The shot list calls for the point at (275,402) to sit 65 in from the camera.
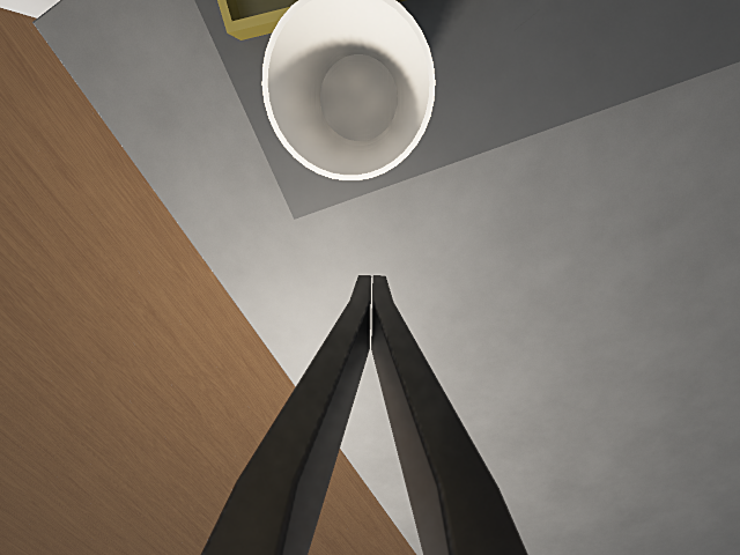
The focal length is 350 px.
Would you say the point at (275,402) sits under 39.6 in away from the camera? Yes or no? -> No.
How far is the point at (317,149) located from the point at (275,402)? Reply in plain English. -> About 55.3 in, straight-line.
